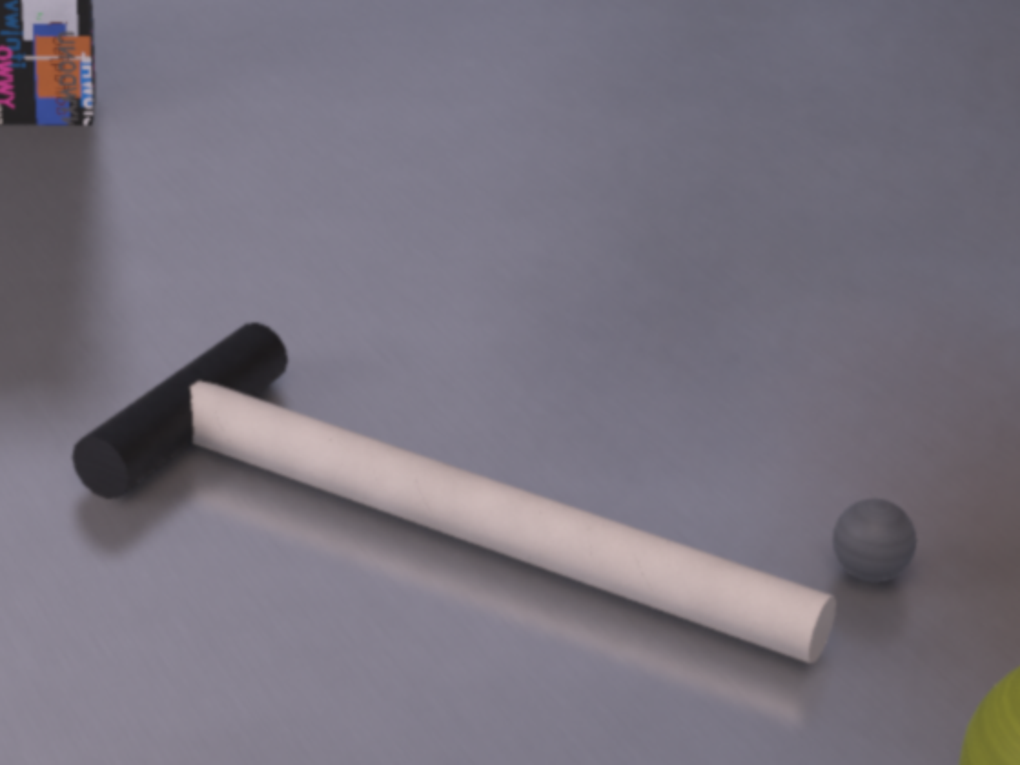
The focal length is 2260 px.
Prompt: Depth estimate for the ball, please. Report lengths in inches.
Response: Approximately 32.5 inches

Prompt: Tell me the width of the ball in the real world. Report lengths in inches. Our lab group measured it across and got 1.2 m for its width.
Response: It looks closer to 1.2 inches, so I'd double-check that 1.2 m.

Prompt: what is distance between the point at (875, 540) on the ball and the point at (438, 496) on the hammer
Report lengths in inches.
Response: Approximately 6.4 inches

